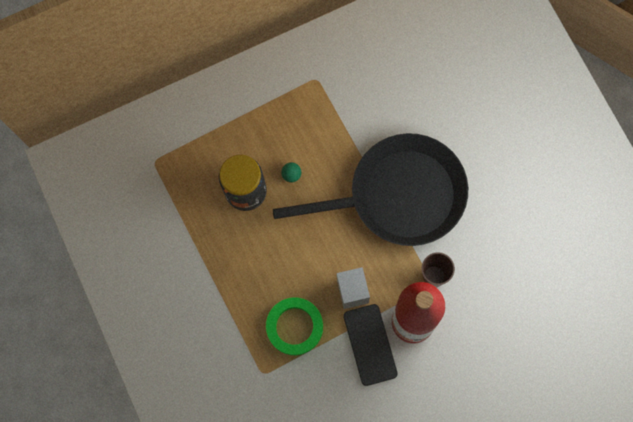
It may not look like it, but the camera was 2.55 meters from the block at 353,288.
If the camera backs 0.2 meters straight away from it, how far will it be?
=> That would be 2.75 meters.
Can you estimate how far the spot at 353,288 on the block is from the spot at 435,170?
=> Straight line: 0.4 meters.
